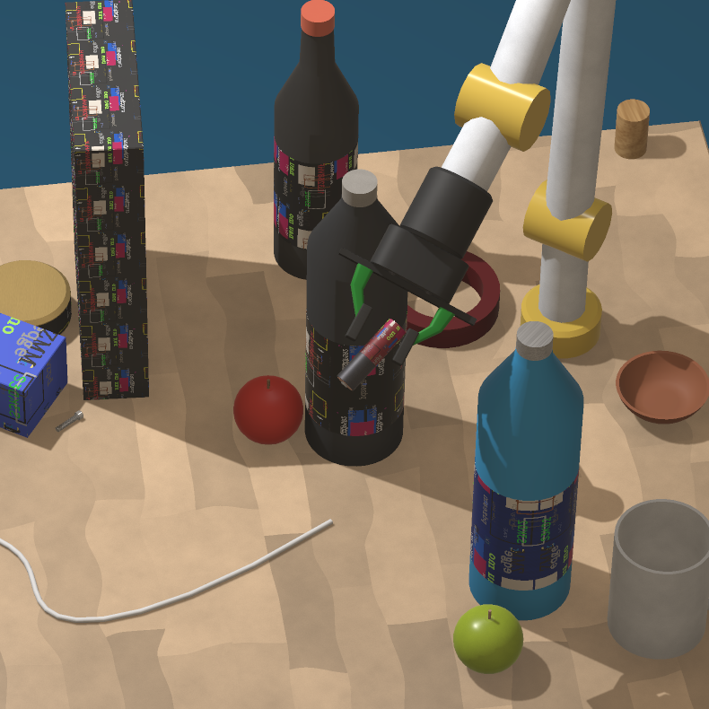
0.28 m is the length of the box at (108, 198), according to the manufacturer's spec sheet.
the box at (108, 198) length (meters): 0.28
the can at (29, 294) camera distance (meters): 3.35
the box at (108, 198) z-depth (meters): 3.17
